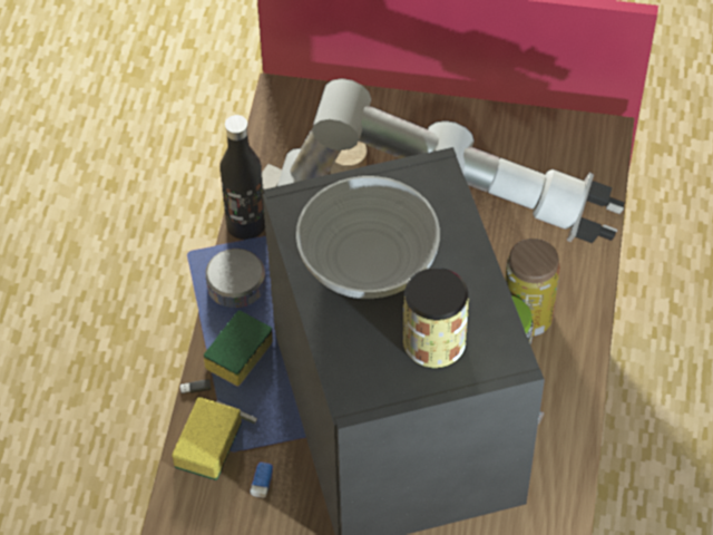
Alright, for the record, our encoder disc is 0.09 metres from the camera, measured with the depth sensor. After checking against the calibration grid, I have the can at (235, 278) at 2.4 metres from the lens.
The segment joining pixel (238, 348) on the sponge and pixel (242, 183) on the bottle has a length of 0.22 metres.
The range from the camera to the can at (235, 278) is 2.4 metres.
